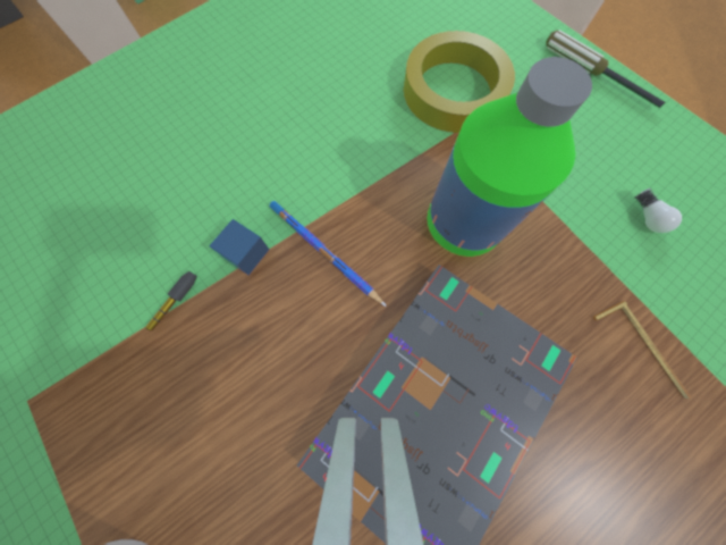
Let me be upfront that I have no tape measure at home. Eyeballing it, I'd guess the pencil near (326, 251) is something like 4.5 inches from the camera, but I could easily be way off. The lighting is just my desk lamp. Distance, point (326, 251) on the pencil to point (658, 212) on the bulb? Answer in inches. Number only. 11.2
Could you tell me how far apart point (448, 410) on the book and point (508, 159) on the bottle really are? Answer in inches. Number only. 6.6
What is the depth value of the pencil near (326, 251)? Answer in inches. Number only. 10.9
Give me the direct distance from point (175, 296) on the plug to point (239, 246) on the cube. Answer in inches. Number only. 2.6
